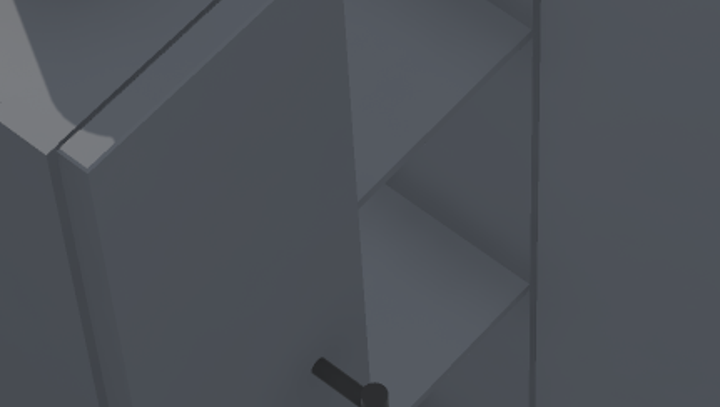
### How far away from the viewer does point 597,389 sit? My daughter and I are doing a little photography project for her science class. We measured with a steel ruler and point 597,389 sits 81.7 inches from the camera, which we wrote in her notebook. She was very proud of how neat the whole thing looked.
81.7 inches

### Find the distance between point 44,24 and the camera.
~57.4 inches

